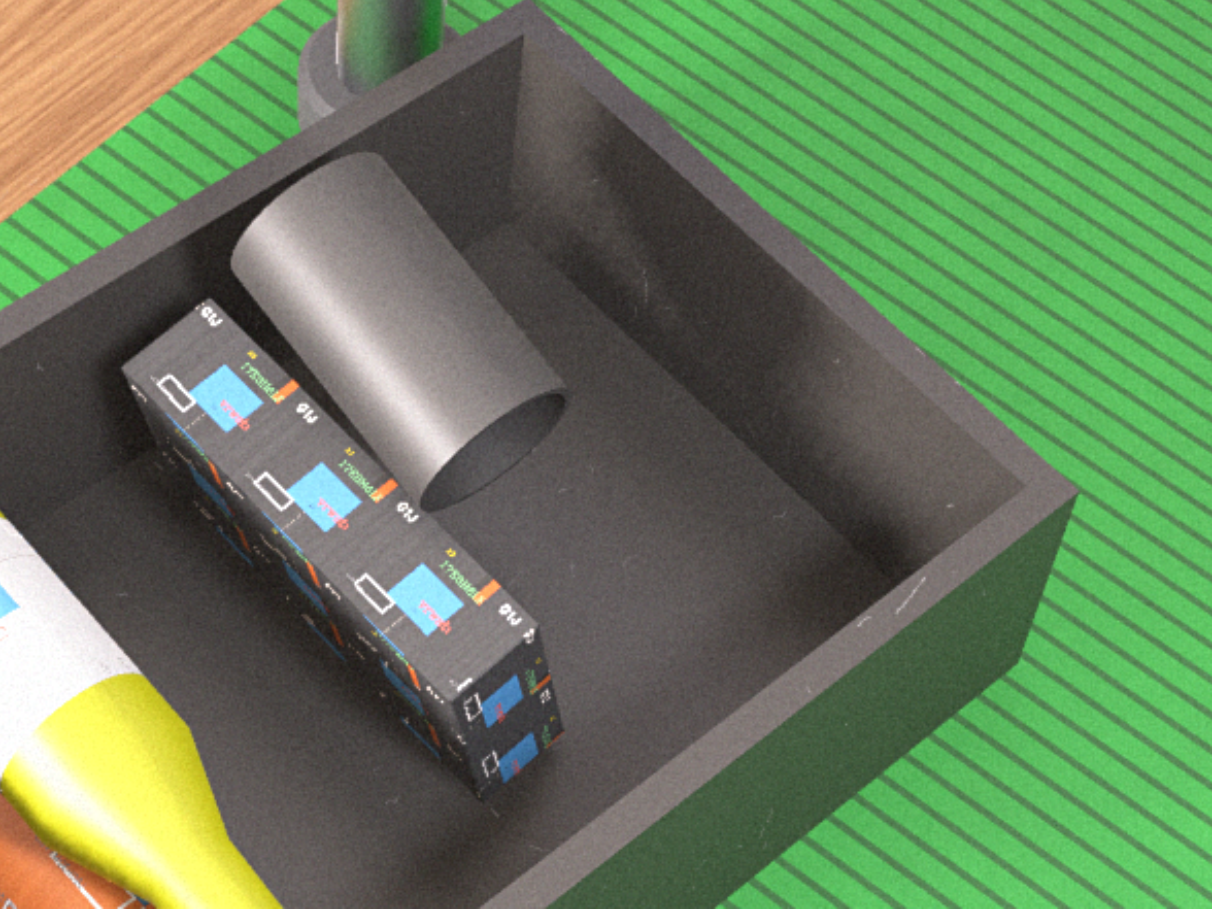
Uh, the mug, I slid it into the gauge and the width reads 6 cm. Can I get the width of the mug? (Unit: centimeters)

6 cm

